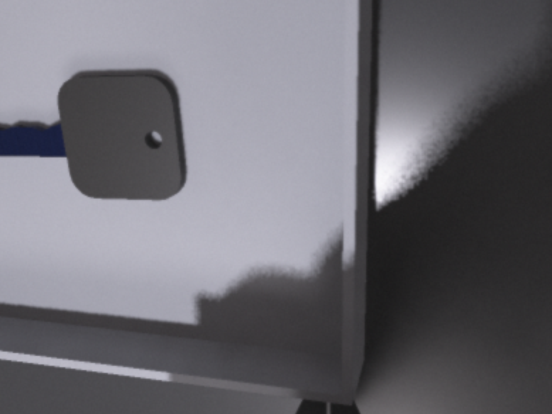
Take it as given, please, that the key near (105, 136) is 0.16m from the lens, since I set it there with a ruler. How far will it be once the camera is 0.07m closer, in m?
0.09m.
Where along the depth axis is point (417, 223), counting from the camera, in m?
About 0.151m.
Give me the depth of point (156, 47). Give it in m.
About 0.152m.
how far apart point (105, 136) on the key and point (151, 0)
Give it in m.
About 0.037m.
